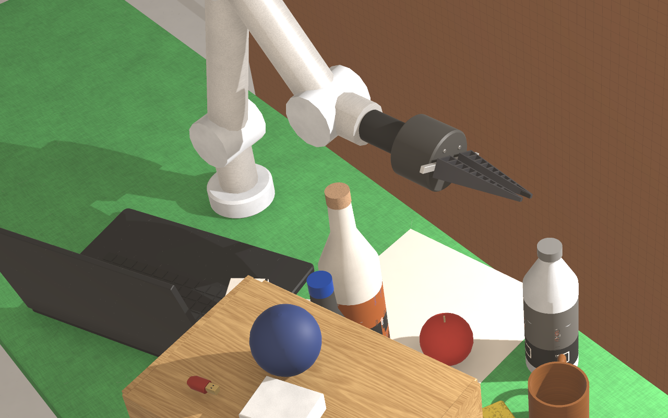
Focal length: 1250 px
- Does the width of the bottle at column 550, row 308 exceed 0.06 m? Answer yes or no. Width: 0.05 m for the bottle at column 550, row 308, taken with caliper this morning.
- No
